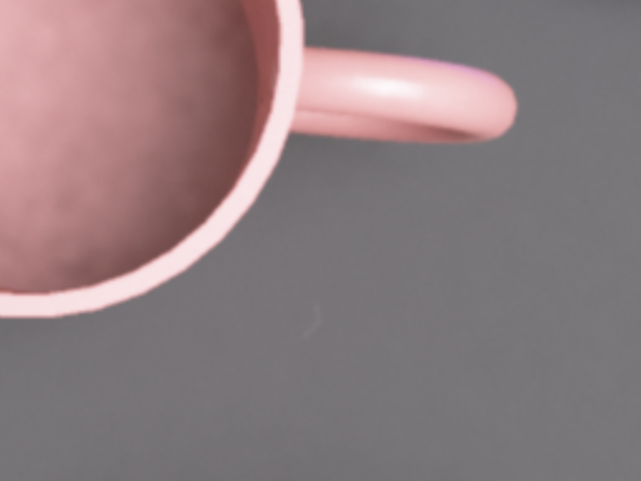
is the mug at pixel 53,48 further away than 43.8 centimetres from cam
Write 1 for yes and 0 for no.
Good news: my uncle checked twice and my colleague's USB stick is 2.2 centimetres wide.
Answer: 1
